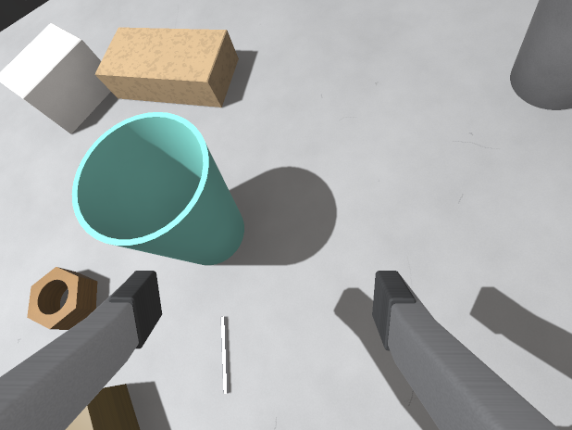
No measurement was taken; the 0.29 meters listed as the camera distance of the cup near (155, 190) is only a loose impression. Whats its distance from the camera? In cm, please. 22.6 centimetres
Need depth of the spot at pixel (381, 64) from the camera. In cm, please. 28.5 centimetres
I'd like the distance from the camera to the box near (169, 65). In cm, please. 28.2 centimetres
